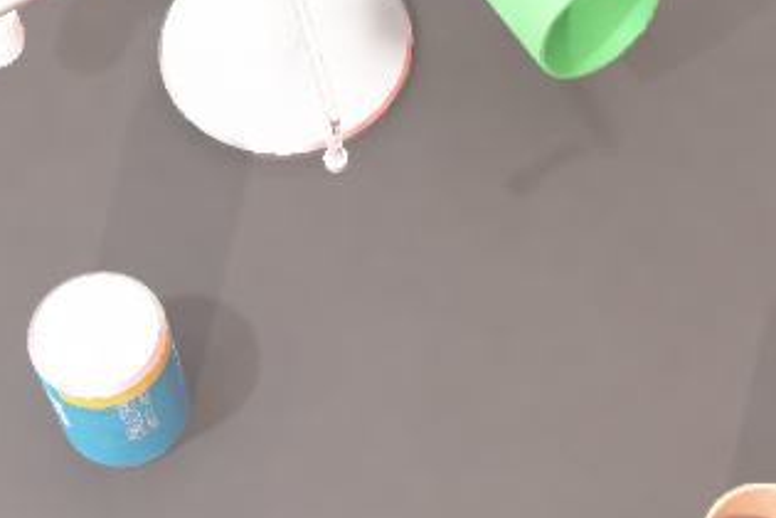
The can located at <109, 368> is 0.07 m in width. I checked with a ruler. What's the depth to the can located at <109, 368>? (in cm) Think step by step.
Real size ≈ 7.0 cm (from the question)
Opposite edges: (47, 390), (173, 348)
Size in the image = √((173 − 47)² + (390 − 348)²) = 133 px
Focal length ≈ 2060 px
Distance = focal length × real size / size in the image = 2060 × 7.0 / 133 = 108.4 cm
